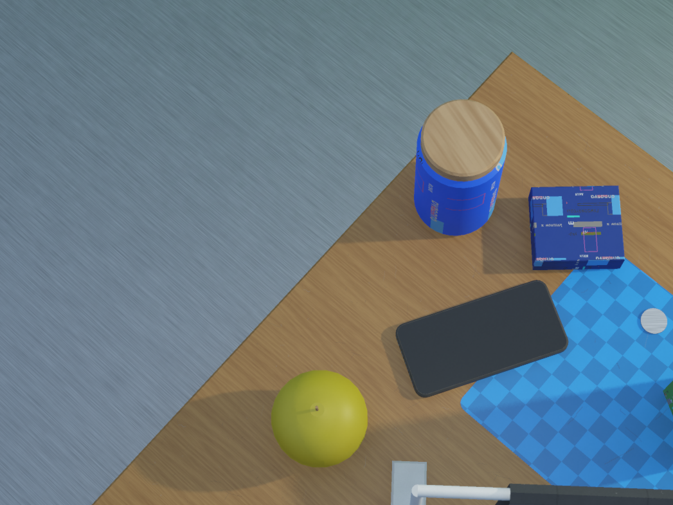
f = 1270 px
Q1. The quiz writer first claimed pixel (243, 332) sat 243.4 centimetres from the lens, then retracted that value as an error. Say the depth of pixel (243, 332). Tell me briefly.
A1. 207.3 centimetres from the camera.

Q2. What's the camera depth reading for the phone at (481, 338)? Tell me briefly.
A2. About 113.4 centimetres from the camera.

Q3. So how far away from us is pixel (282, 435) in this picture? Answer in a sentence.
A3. I'd estimate 106.3 centimetres.

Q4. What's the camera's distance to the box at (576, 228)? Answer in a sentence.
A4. It's 114.3 centimetres away.

